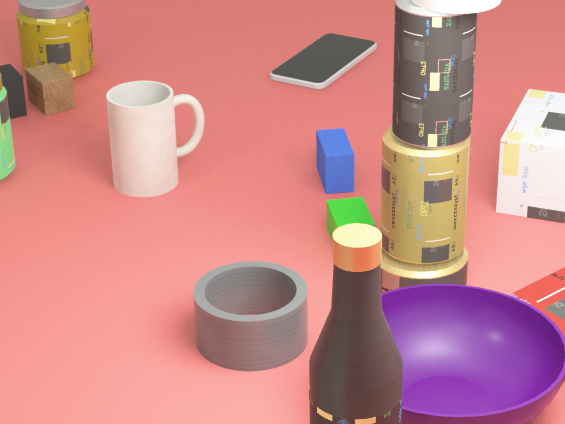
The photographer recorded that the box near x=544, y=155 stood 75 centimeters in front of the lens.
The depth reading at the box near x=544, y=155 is 75 centimeters.
